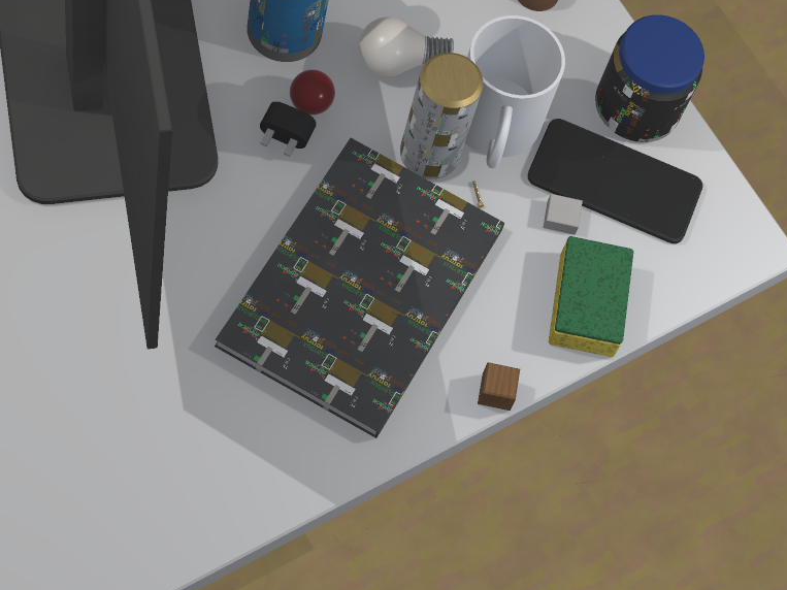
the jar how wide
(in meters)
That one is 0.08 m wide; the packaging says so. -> It's 0.08 m, as stated.
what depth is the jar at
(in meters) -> 1.78 m.
